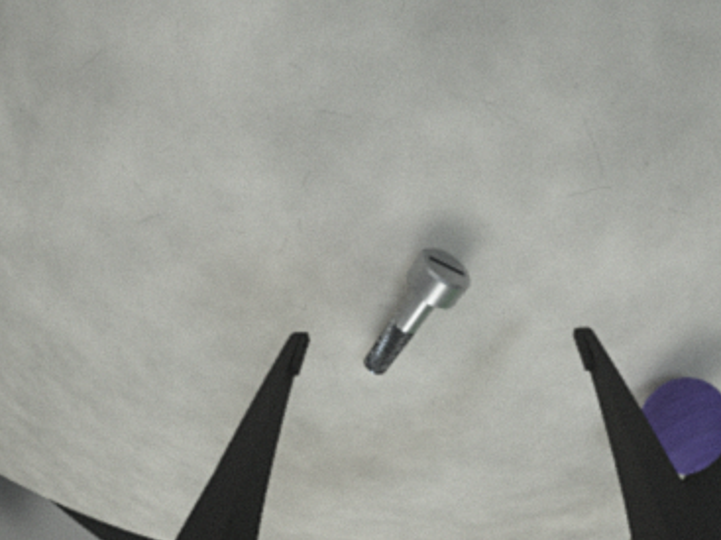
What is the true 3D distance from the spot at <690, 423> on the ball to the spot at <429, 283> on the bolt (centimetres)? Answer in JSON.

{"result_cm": 15.3}

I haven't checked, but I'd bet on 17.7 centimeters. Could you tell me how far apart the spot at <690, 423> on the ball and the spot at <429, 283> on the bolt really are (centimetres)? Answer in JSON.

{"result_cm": 15.3}

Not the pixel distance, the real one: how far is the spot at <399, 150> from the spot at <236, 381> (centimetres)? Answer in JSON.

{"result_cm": 16.2}

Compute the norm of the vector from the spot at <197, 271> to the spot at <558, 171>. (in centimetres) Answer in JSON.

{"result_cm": 16.2}

